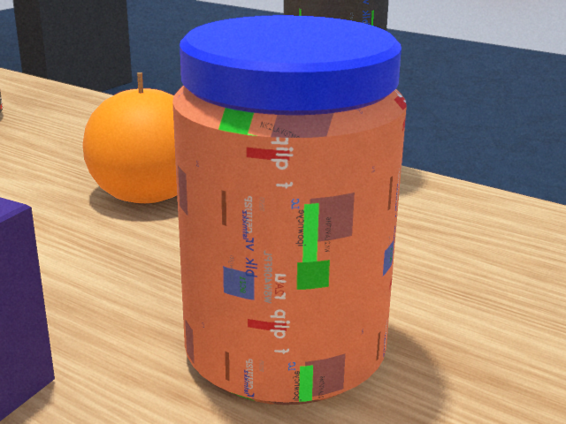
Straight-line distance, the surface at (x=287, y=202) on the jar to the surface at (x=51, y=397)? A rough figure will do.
Roughly 11 centimeters.
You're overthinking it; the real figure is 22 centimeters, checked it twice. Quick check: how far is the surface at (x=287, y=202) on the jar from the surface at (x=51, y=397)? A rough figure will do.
22 centimeters, going by the figure you gave.
